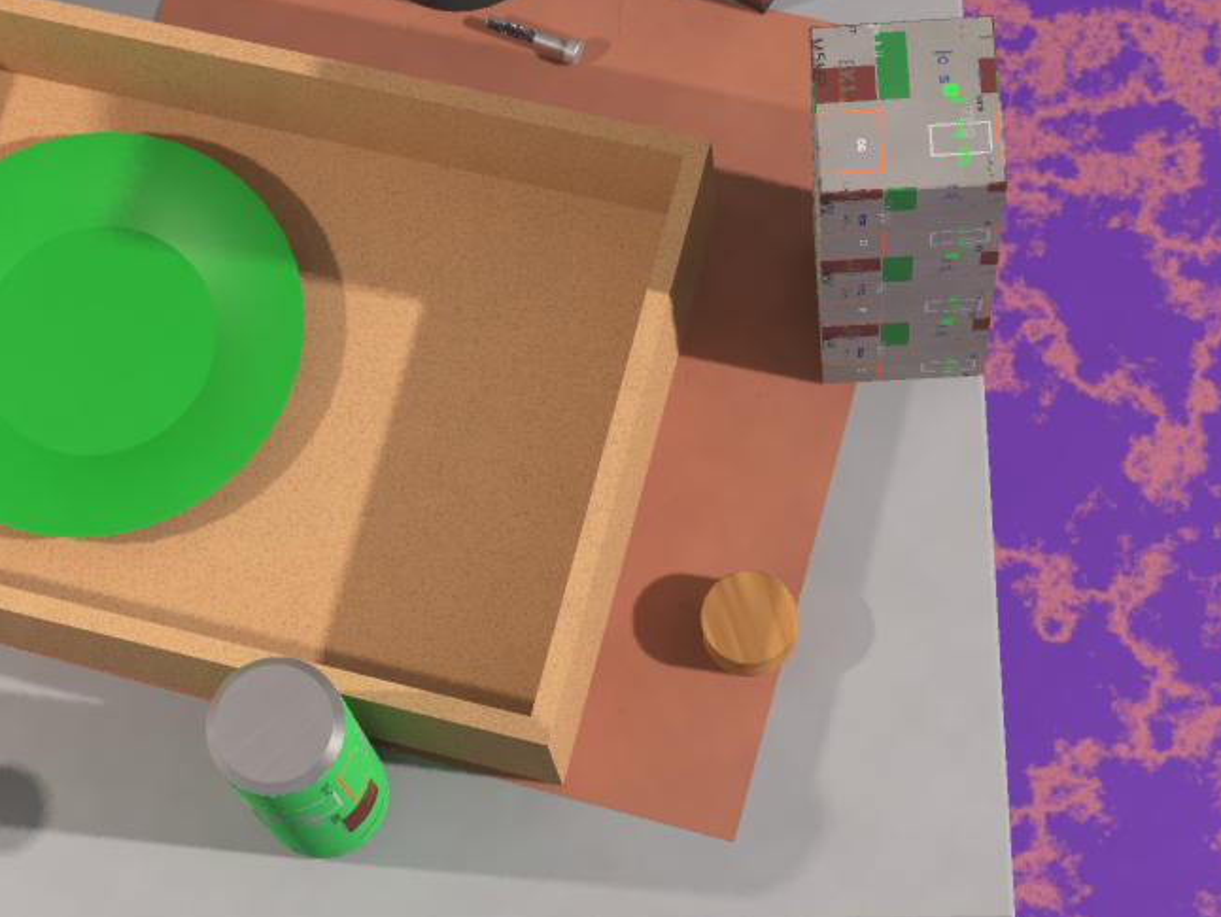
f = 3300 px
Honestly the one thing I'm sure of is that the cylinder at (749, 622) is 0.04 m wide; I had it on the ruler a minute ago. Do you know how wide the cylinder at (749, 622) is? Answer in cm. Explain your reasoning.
Real span = 4.0 cm (your figure)
There's nothing to calculate: the width is 4.0 cm.
